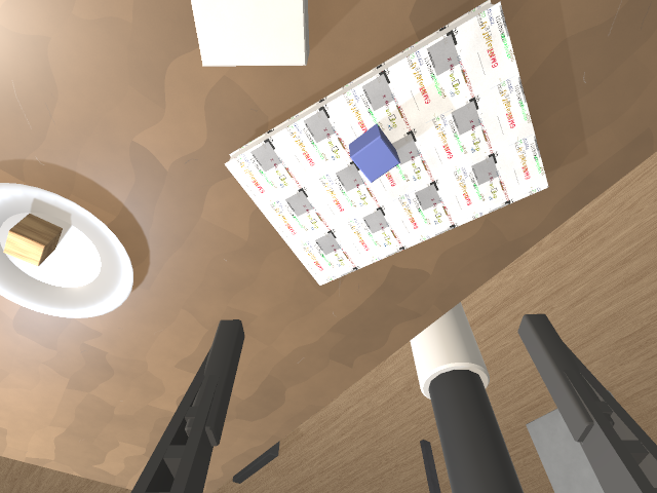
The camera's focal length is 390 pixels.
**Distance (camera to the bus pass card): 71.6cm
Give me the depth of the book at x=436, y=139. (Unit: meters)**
0.307

